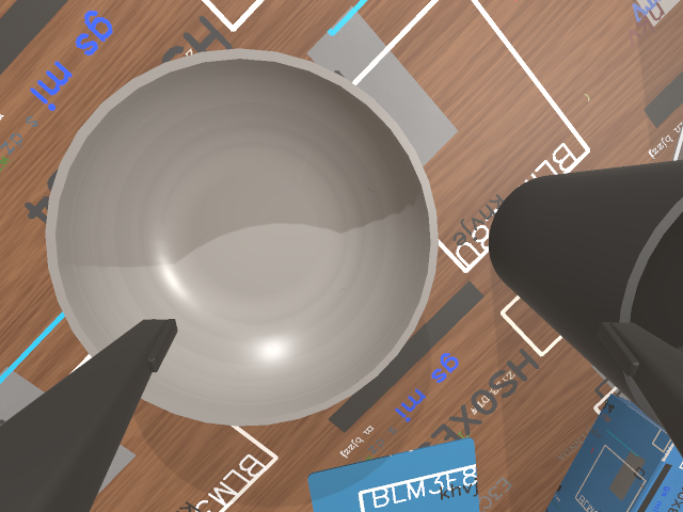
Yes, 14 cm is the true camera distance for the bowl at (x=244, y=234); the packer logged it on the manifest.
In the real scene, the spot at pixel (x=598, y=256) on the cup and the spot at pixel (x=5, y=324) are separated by 15.9 cm, point to point.
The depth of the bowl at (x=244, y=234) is 14 cm.
